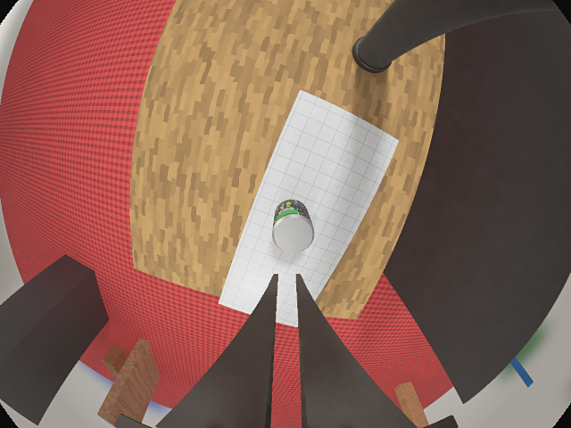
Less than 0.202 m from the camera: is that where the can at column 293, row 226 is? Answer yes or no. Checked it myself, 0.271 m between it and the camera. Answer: No.
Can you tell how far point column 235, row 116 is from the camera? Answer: 0.303 m.
